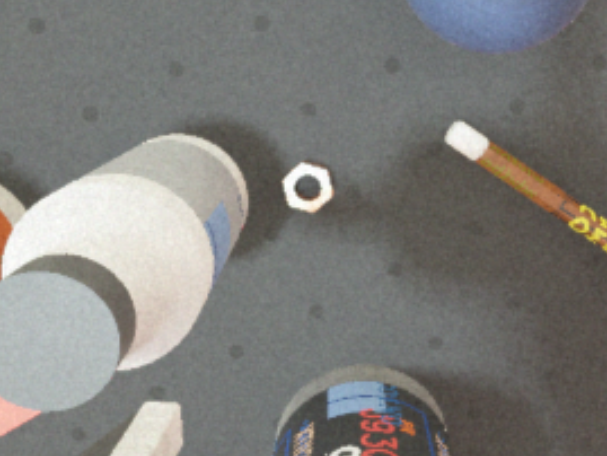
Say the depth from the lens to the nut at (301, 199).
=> About 28.5 cm
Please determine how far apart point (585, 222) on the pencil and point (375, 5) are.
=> About 11.2 cm
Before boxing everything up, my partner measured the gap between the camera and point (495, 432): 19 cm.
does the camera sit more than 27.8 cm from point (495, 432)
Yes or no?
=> No
